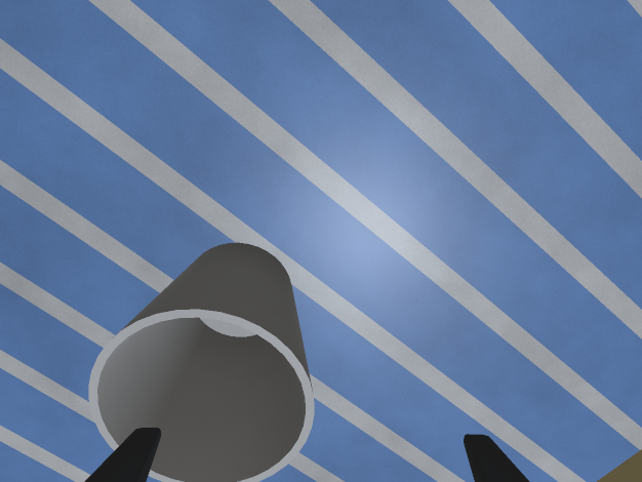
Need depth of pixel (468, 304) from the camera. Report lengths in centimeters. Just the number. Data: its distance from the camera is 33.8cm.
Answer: 33.8
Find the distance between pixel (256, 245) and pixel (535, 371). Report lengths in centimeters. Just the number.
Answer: 22.5
